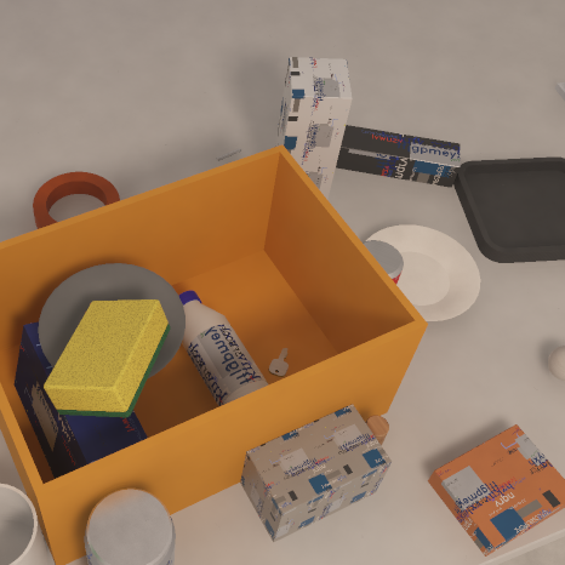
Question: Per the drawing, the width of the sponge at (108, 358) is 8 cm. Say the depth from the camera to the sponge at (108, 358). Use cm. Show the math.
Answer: Physical span = 8.0 cm (as stated)
Opposite edges: (70, 339), (148, 375)
Span in pixels = √((148 - 70)² + (375 - 339)²) = 86 px
Focal length ≈ 830 px
Distance = focal length · physical span / span in pixels = 830 · 8.0 / 86 = 77.2 cm
